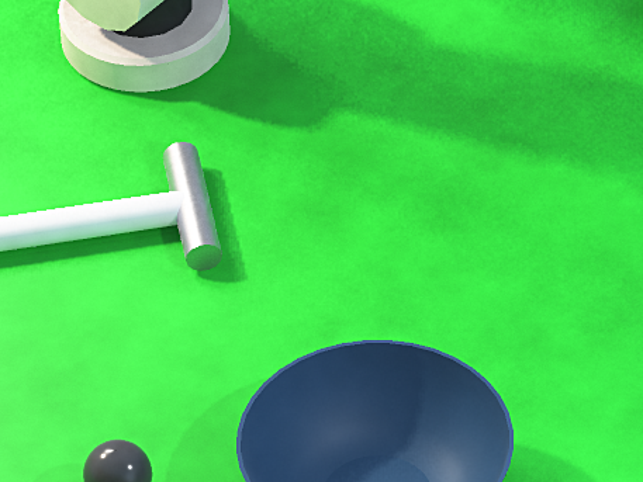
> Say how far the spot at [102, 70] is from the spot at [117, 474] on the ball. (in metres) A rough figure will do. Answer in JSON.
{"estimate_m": 0.4}
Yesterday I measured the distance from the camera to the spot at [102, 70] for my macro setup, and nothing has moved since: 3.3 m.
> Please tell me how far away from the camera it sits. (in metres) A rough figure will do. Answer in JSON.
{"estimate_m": 3.3}
